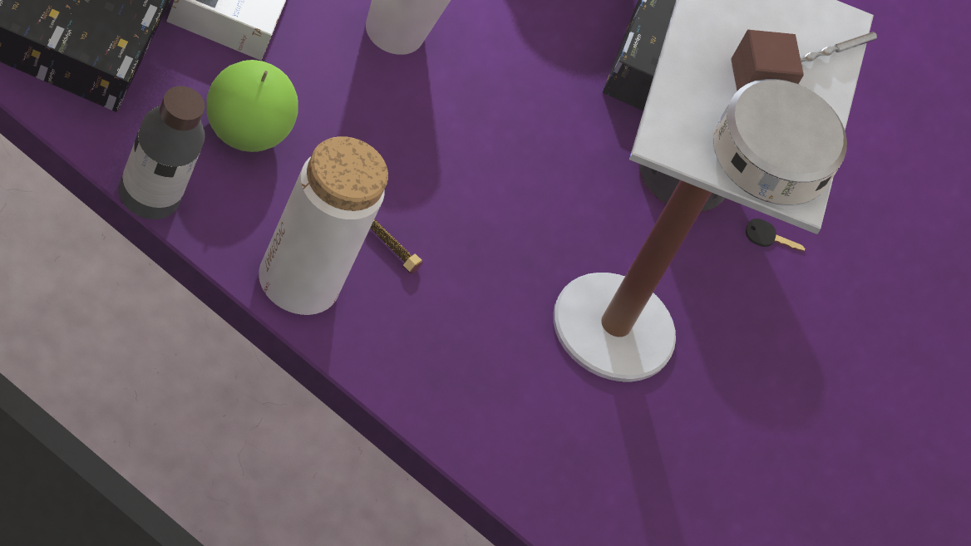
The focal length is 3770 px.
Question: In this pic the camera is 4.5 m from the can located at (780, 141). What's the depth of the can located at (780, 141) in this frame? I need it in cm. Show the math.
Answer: Depth ≈ 450.0 cm (given)
So the depth is 450.0 cm.
